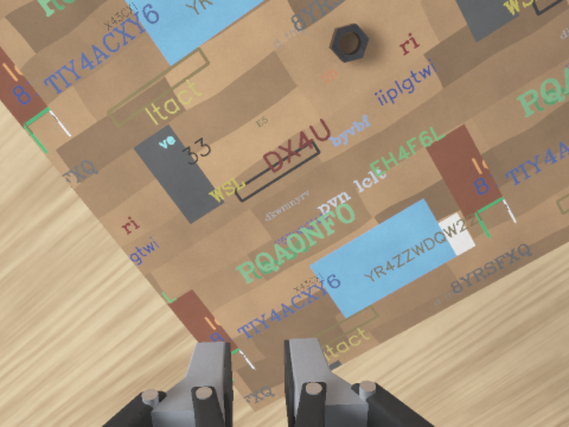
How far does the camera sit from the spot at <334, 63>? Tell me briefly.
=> Looks like 277 mm.
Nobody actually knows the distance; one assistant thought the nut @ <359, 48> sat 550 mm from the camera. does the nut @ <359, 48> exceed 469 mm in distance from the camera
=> No
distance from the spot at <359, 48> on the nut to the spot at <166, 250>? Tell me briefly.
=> Straight line: 148 mm.
